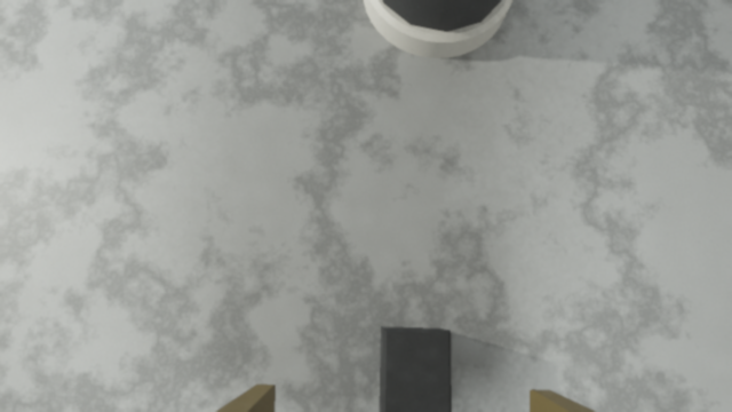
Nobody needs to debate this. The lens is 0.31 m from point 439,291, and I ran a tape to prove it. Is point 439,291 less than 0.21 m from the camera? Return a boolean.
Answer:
false
